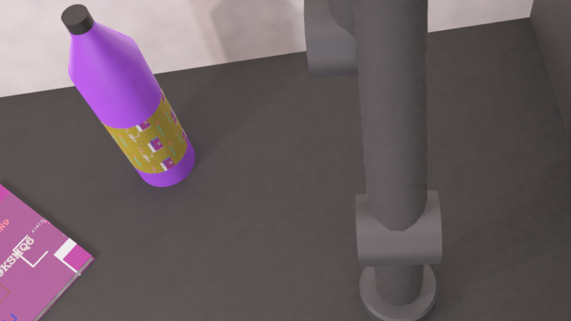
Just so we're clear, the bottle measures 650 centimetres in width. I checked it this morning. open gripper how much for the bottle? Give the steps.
650 centimetres can't be right, so I'll go by the picture.
Distance: about 79.7 cm
Opposite edges: (96, 114), (152, 73)
Apparent size = sqrt((152 - 96)^2 + (114 - 73)^2) = 69 px
Focal length: about 650 px
Real size = distance * apparent size / focal length = 79.7 * 69 / 650 = 8.5 cm
